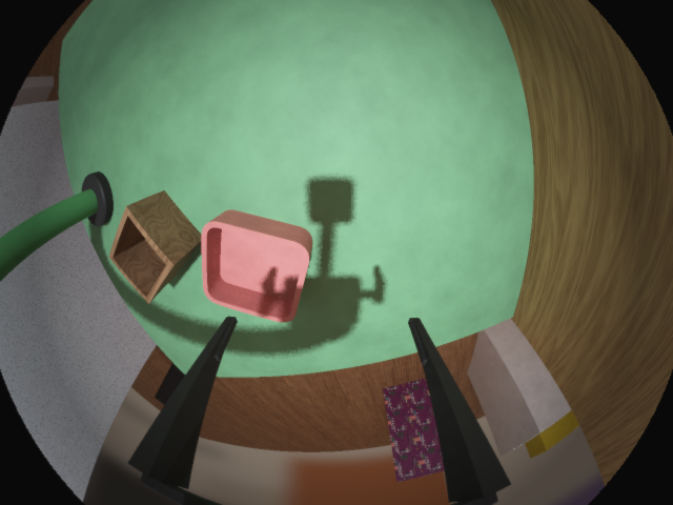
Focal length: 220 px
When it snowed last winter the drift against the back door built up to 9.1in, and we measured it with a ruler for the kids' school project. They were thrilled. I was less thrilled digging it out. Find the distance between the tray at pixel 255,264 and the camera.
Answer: 10.2in
